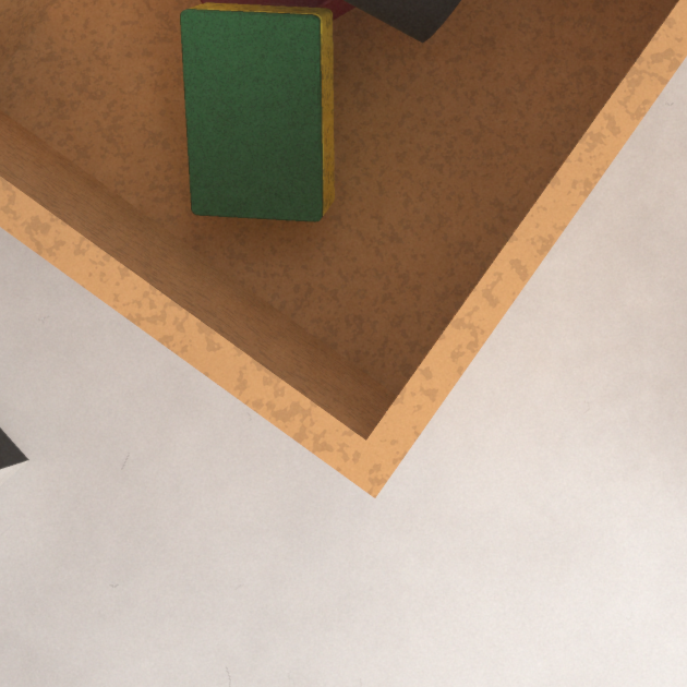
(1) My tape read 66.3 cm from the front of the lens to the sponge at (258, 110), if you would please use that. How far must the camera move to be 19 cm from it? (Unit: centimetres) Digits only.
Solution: 47.3
